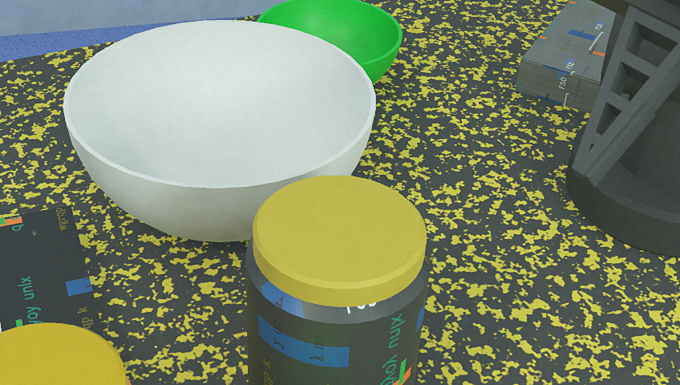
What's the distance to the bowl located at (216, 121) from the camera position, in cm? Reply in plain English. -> The z-distance from the camera to the bowl located at (216, 121) is 68.7 centimeters.
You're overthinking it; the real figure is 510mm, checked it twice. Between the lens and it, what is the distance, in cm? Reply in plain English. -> Relative to the camera, the bowl located at (216, 121) sits at a depth of 51 centimeters.
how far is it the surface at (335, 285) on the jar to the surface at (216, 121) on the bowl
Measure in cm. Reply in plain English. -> The straight-line distance between the surface at (335, 285) on the jar and the surface at (216, 121) on the bowl is 22.2 centimeters.
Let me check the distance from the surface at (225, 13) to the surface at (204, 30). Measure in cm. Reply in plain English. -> Measured point to point, the surface at (225, 13) and the surface at (204, 30) are 153.6 centimeters apart.
